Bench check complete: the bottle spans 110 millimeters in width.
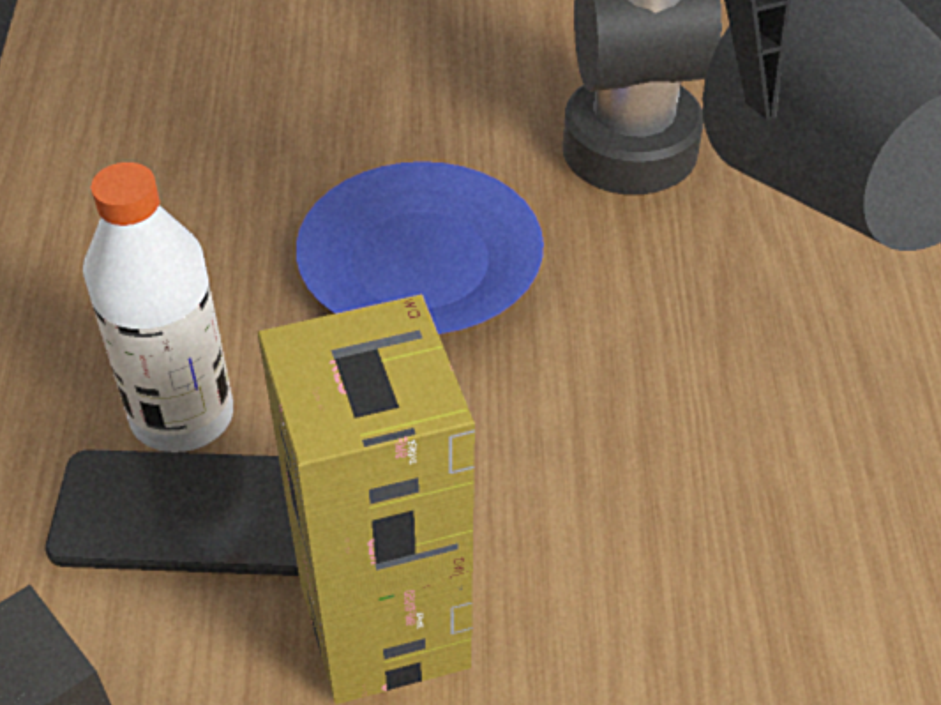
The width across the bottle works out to 110 millimeters.
